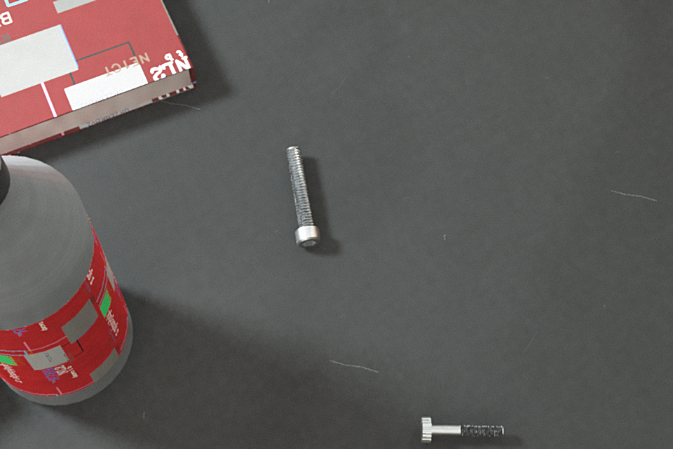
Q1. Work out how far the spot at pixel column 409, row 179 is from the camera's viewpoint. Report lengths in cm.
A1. 58.9 centimetres

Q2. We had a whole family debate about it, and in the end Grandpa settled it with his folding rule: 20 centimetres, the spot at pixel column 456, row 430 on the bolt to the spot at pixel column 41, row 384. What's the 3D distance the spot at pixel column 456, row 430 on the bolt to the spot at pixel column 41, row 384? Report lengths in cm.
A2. 20 centimetres

